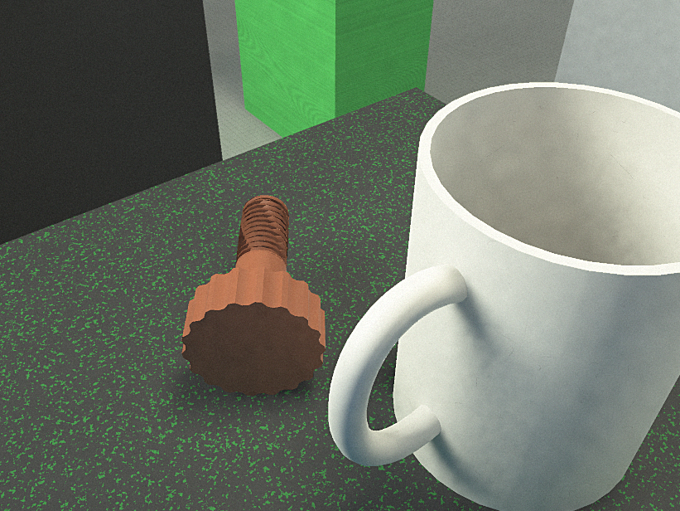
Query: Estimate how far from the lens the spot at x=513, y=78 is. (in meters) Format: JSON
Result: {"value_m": 2.125}
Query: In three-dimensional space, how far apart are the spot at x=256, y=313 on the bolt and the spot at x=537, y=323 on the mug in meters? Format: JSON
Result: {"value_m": 0.093}
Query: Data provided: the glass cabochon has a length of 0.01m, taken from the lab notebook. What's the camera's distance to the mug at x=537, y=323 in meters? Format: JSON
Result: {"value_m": 0.155}
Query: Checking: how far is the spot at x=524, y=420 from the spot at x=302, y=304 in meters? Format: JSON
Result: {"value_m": 0.08}
